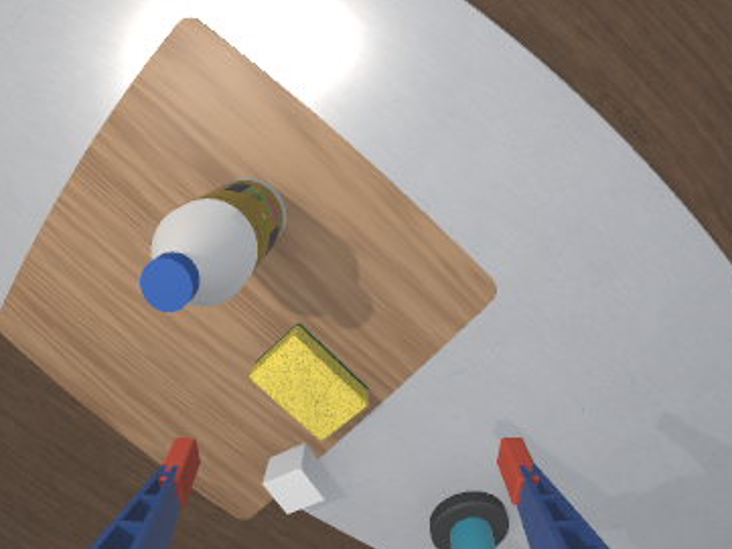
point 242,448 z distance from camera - 52 cm
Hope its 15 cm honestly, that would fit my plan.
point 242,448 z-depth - 52 cm
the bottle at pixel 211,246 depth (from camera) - 29 cm
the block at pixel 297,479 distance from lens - 47 cm
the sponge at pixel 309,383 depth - 46 cm
